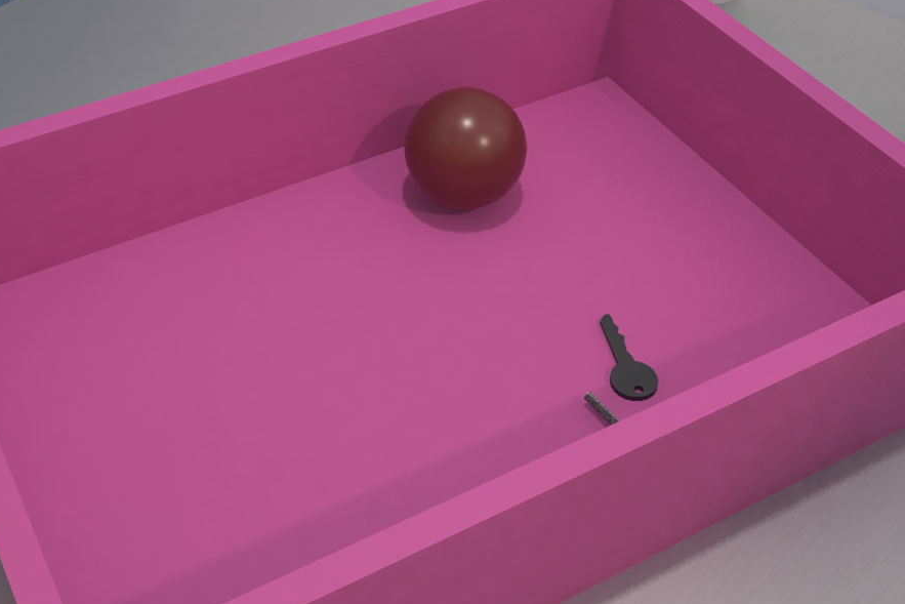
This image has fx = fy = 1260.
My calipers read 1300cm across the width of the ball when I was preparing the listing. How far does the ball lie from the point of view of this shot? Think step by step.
1300cm can't be right, so I'll go by the picture.
True size ≈ 5.5 cm
Edge pixels: (404, 148), (526, 148)
Size in the image = 526 − 404 = 122 px
Depth = focal length × true size ÷ size in the image = 1260 × 5.5 ÷ 122 = 56.8 cm
